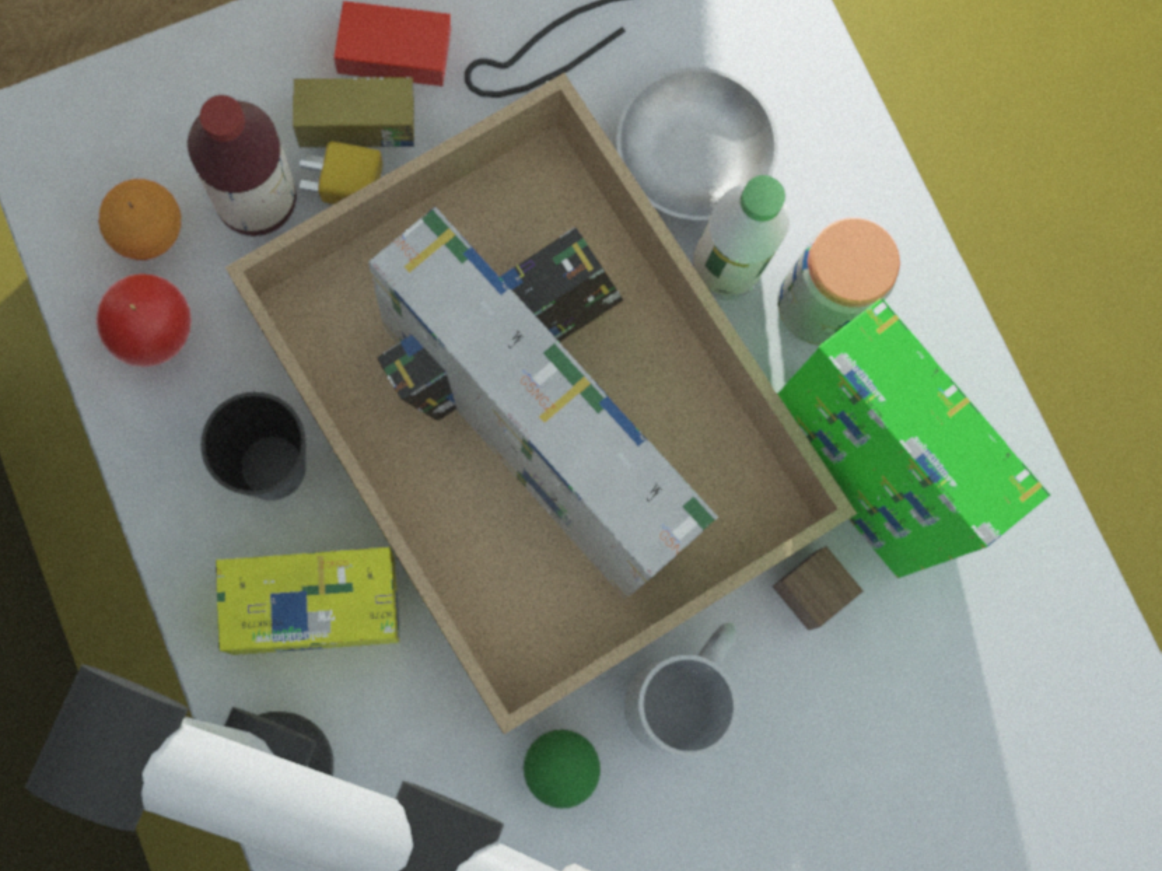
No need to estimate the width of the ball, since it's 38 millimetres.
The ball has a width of 38 millimetres.
